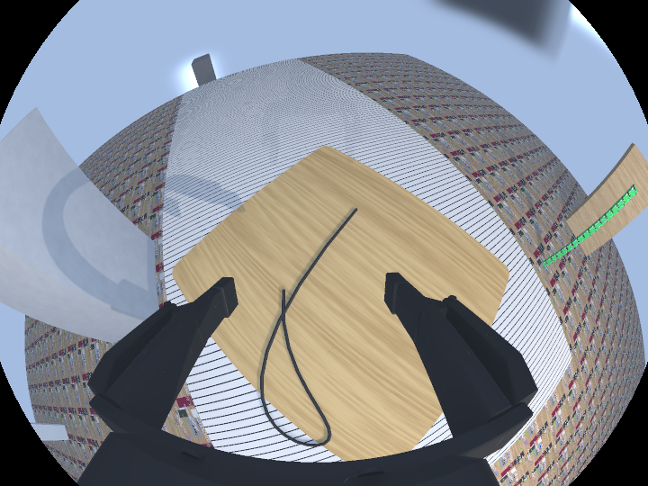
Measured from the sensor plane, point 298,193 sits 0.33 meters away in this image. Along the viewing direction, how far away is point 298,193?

0.33 meters.

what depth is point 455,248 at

0.278 meters.

